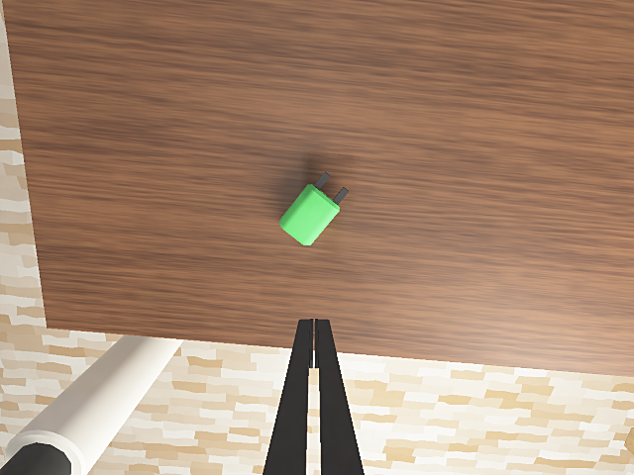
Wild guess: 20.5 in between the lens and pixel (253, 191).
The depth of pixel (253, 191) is 11.5 in.
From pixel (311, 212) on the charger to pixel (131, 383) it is 15.3 in.
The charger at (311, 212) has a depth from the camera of 10.9 in.
